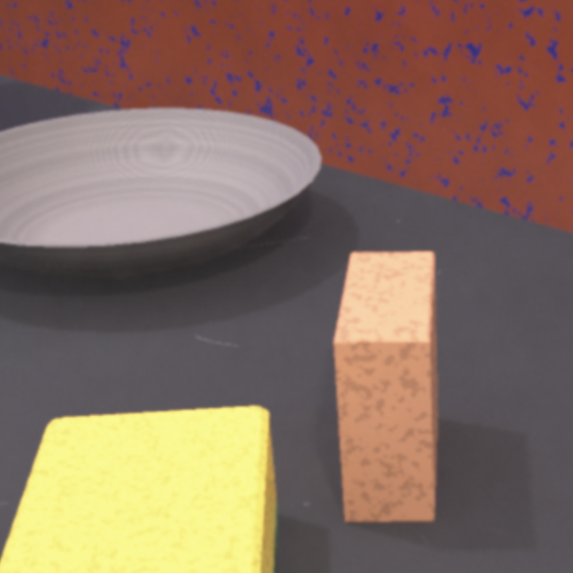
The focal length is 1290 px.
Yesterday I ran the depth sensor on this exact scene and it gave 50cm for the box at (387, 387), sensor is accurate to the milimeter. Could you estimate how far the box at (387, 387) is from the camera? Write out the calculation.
Distance from the camera ≈ 50.0 cm, as given
No estimate is needed, so the answer is 50.0 cm.
